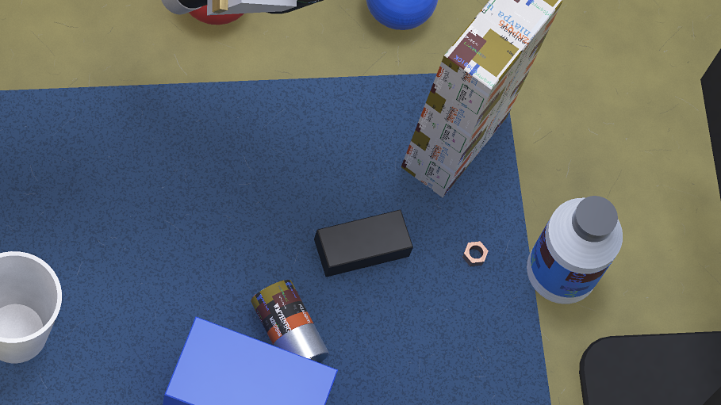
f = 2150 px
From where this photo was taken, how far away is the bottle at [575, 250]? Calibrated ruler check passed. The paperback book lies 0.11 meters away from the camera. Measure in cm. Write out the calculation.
True span ≈ 5.3 cm
Edges: (544, 227), (606, 269)
Span in pixels = √((606 - 544)² + (269 - 227)²) = 75 px
Depth = focal length × true span / span in pixels = 2150 × 5.3 / 75 = 151.9 cm
